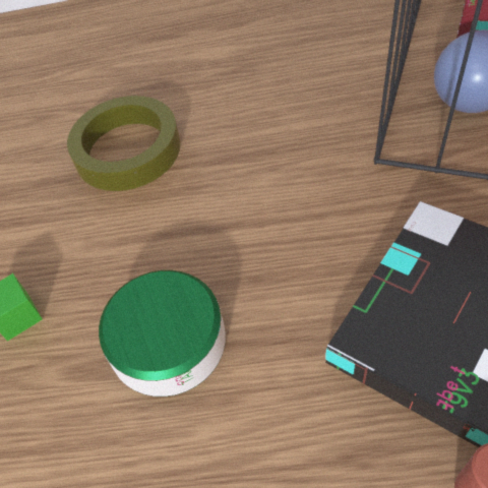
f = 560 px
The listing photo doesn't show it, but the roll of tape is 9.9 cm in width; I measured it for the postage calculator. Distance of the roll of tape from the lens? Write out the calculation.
Real size = 9.9 cm (from the question)
Opposite edges: (74, 163), (175, 123)
Size in the image = √((175 − 74)² + (163 − 123)²) = 109 px
Depth = focal length × real size ÷ size in the image = 560 × 9.9 ÷ 109 = 50.9 cm
